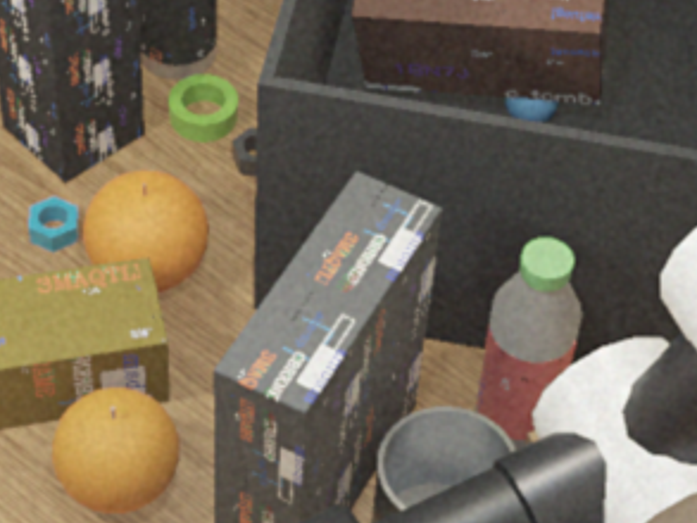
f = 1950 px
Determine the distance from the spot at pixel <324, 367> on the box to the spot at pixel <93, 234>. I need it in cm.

roughly 29.4 centimeters

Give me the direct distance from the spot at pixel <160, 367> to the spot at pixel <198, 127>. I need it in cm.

roughly 23.1 centimeters

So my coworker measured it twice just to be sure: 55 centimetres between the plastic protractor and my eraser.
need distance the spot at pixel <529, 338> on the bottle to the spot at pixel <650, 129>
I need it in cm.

roughly 33 centimeters

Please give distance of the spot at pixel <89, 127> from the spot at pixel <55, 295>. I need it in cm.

roughly 16.7 centimeters

